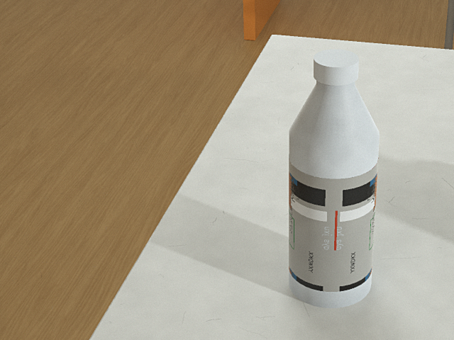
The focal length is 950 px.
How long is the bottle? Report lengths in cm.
~19 centimetres.
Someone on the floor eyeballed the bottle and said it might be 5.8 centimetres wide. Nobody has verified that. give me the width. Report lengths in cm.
~6.1 centimetres.
